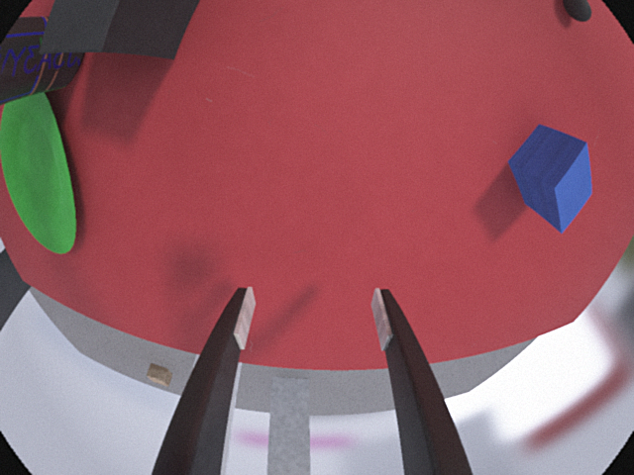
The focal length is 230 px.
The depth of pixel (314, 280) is 166 mm.
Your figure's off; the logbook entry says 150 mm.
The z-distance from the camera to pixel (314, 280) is 150 mm.
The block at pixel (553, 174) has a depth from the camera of 72 mm.
